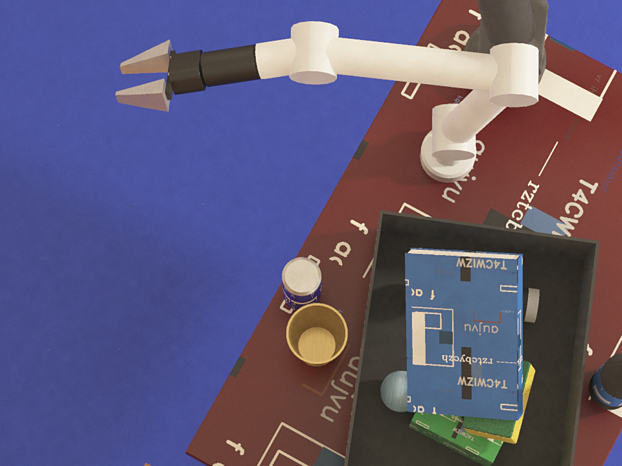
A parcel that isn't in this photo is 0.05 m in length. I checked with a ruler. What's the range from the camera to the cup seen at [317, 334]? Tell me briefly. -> Approximately 2.78 m.
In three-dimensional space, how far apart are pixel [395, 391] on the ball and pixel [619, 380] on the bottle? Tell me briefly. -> 0.31 m
